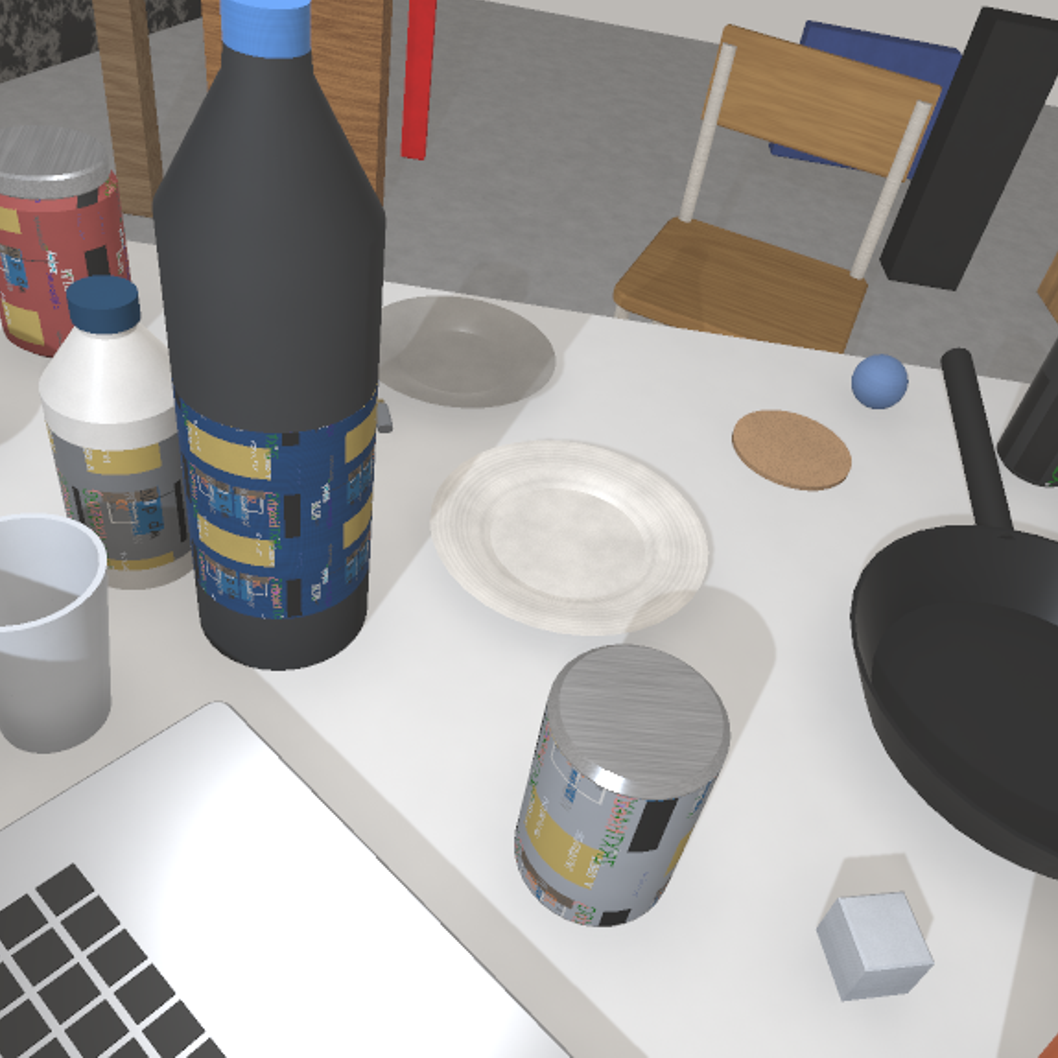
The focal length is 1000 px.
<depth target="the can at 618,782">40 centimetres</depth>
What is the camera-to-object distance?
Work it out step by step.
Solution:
Depth ~ 40.0 cm (your figure)
There's nothing to calculate: the depth is 40.0 cm.
